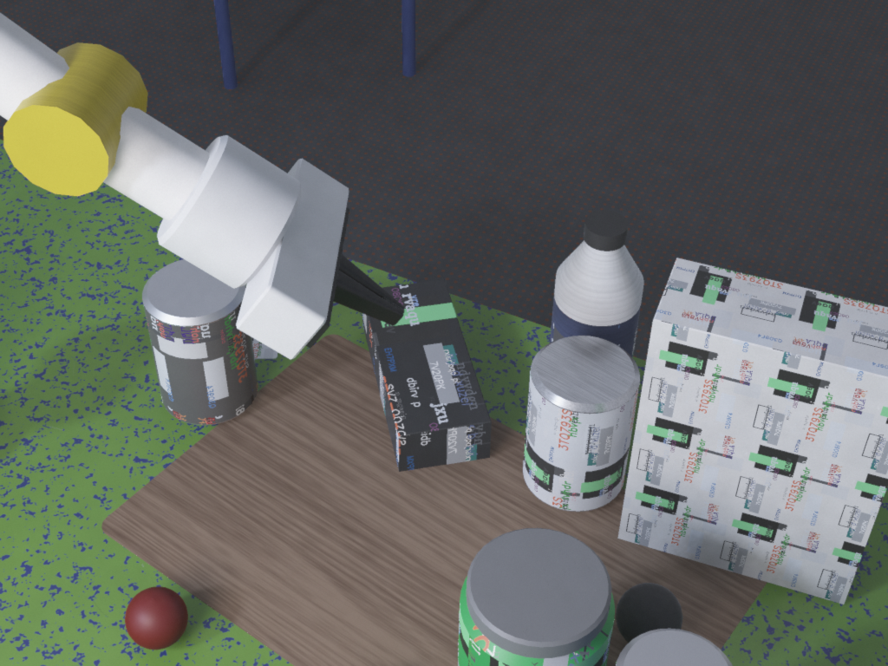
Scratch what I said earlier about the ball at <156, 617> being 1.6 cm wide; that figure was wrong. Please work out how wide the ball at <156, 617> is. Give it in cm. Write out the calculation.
Distance from the camera ≈ 83.0 cm
Opposite edges: (125, 617), (187, 617)
Span in the image = 187 − 125 = 62 px
Focal length ≈ 1310 px
True span = distance from the camera × span in the image / focal length = 83.0 × 62 / 1310 = 3.9 cm
